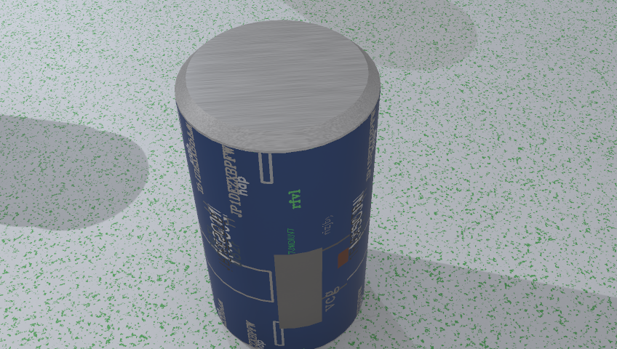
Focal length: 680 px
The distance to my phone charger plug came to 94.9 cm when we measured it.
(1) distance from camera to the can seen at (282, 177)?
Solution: 20.4 cm
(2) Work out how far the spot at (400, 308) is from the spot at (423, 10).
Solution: 24.2 cm
